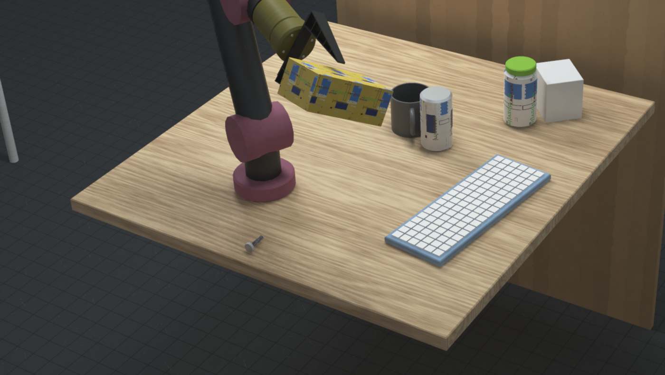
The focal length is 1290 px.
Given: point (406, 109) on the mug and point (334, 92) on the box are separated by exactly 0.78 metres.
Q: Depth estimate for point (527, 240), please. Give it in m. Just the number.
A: 3.07
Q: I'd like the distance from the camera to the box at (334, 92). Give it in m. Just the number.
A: 2.69
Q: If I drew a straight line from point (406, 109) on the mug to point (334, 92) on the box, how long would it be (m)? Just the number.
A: 0.78
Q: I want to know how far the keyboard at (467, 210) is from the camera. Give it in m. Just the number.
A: 3.15
